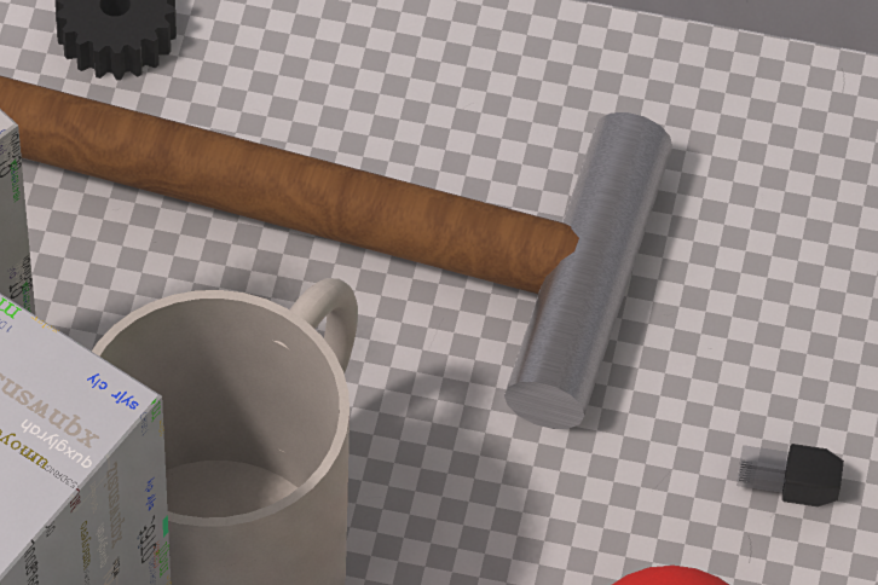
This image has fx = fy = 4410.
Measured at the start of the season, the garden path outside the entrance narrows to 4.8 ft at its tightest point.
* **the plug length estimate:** 0.1 ft.
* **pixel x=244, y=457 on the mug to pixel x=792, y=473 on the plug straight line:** 0.6 ft.
